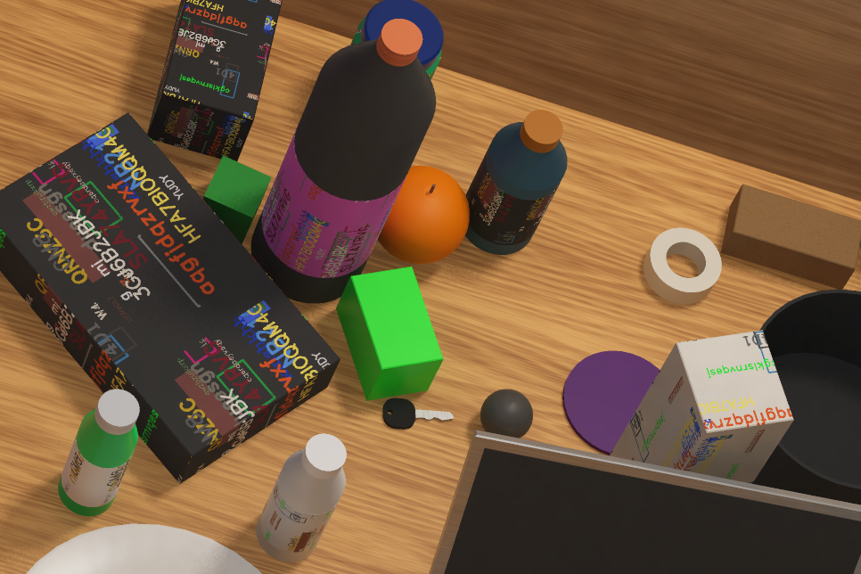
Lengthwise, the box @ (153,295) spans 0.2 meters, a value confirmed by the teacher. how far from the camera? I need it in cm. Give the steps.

True size ≈ 20.0 cm (from the question)
Edges: (43, 164), (264, 427)
Apparent size = √((264 - 43)² + (427 - 164)²) = 344 px
Focal length ≈ 4790 px
Depth = focal length × true size / apparent size = 4790 × 20.0 / 344 = 278.5 cm
